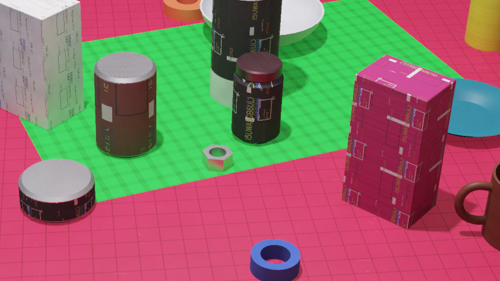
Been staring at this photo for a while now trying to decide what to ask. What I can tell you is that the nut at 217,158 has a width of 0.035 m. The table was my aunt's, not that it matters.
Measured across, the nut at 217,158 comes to 0.035 m.
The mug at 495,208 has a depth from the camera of 1.211 m.
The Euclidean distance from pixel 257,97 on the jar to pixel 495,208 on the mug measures 0.311 m.
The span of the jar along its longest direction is 0.112 m.
